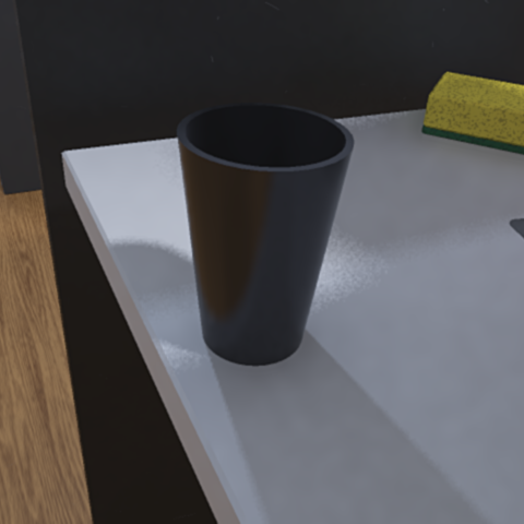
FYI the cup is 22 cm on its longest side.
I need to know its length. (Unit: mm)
220 mm
